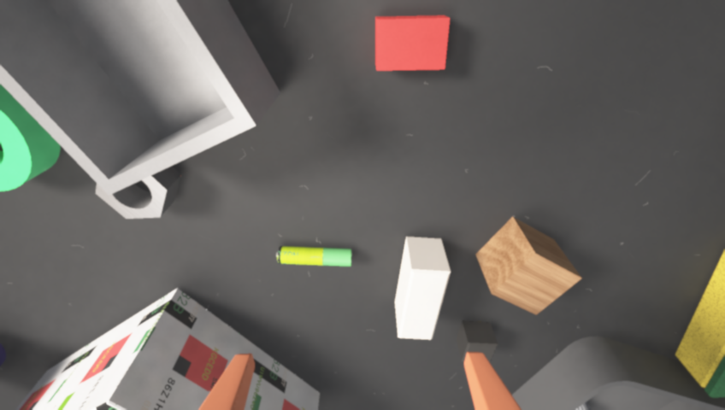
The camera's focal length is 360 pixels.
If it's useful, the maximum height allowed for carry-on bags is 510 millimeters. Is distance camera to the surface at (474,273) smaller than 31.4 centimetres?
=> Yes
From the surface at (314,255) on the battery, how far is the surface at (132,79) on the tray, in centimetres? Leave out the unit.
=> 12.6
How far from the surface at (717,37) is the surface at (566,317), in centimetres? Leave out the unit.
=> 18.1
